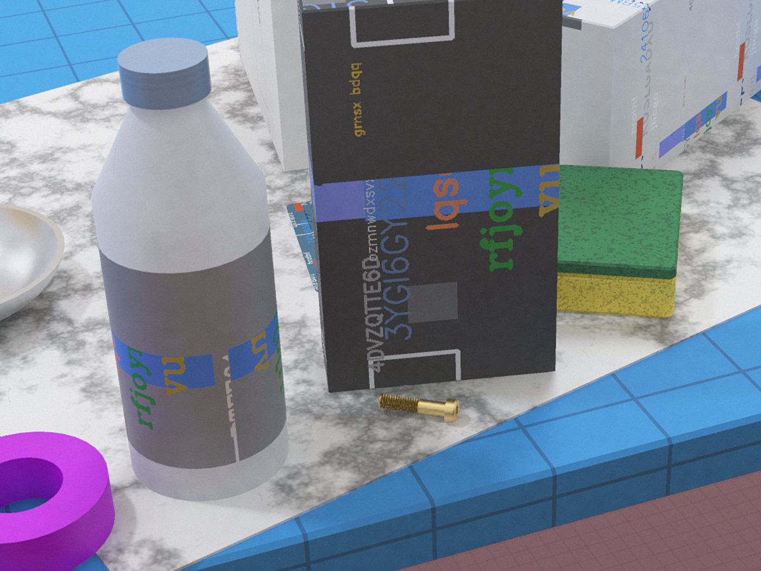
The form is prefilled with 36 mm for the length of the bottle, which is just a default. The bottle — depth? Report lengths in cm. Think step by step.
True span ≈ 17.0 cm
Edge pixels: (156, 38), (223, 498)
Span in the image = sqrt((223 - 156)^2 + (498 - 38)^2) = 465 px
Focal length ≈ 1580 px
Depth = focal length * true span / span in the image = 1580 * 17.0 / 465 = 57.8 cm
